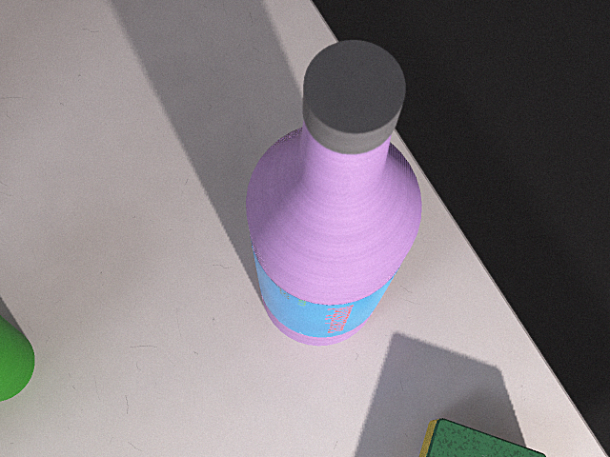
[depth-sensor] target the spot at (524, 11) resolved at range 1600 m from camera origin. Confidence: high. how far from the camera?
I think there's been a mix-up: it looks like 1620 millimetres, not 1600 m.
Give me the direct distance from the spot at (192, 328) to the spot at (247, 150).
~127 millimetres
